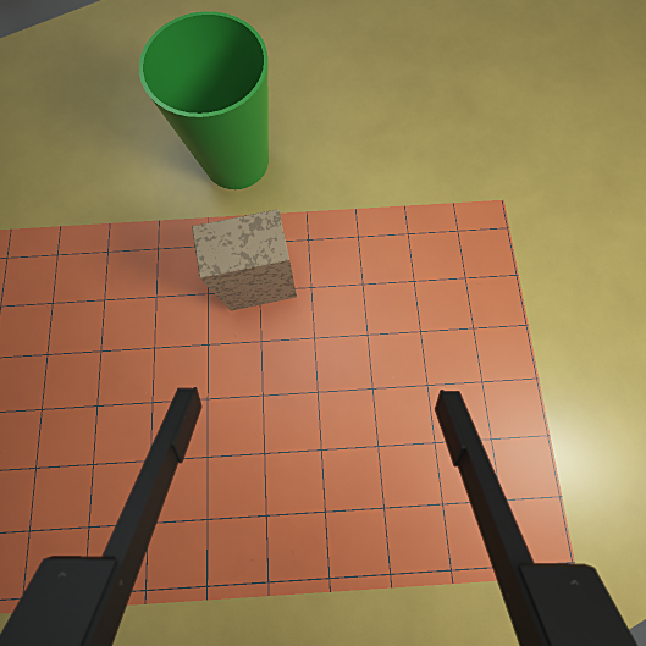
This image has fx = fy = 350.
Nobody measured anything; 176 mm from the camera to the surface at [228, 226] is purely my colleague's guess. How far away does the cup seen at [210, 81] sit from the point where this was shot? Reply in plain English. 301 mm, roughly.
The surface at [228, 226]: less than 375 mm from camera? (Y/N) Y
